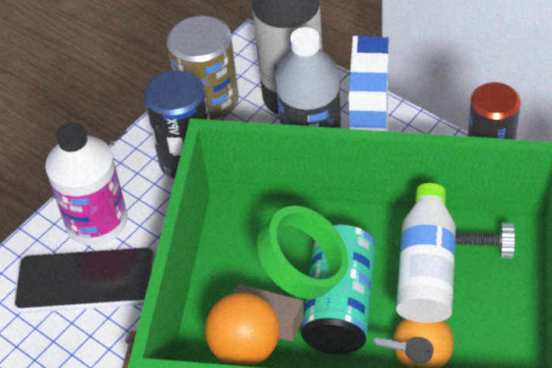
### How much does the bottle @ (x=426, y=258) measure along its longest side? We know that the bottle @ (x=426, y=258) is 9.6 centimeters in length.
9.6 centimeters end to end.

